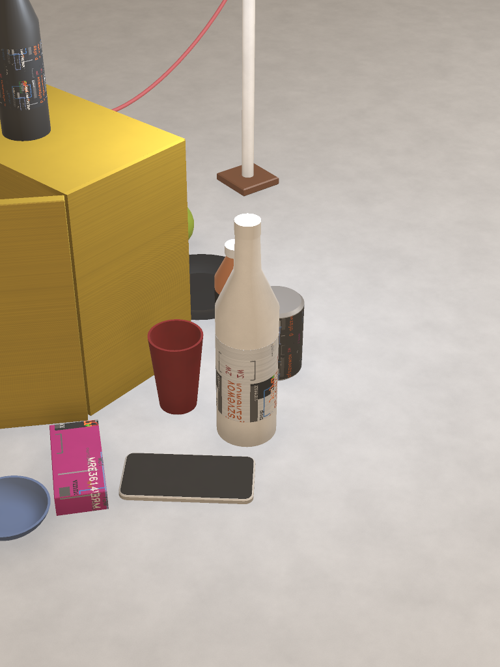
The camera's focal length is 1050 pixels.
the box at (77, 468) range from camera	122.7 centimetres
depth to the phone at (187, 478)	124.4 centimetres
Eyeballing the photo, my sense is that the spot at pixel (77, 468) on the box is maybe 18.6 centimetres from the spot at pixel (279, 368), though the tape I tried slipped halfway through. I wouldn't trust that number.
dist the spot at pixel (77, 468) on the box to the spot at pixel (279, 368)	31.4 centimetres
